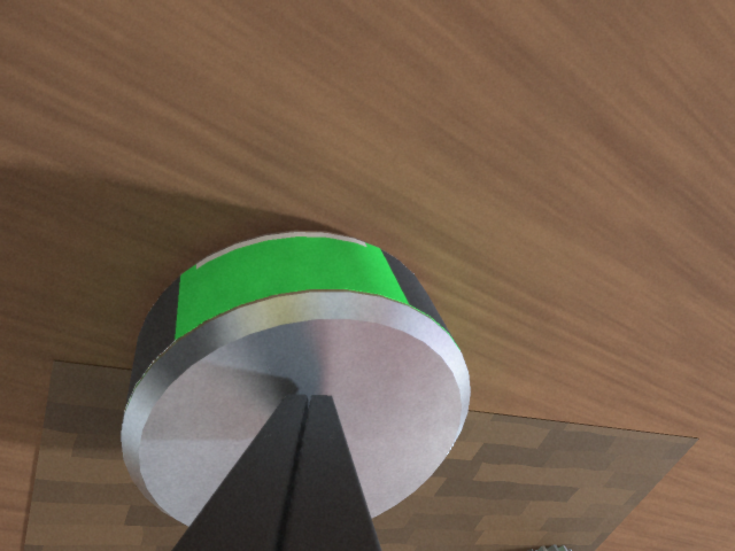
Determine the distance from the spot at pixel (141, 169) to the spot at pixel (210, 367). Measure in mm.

48 mm

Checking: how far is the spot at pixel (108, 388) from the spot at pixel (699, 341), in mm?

206 mm

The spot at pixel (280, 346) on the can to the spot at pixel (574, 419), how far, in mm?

148 mm

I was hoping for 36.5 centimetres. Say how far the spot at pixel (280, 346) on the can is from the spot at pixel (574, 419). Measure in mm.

148 mm

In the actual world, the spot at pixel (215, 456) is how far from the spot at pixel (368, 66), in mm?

95 mm

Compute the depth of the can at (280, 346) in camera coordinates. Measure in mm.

110 mm

